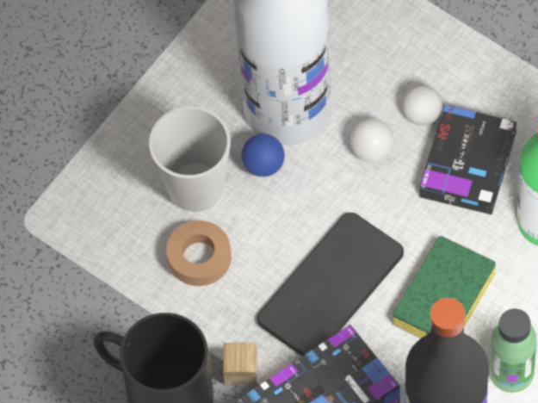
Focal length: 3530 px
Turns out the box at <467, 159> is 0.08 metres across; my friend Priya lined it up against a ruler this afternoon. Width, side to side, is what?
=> 0.08 metres
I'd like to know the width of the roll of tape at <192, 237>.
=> 0.07 metres
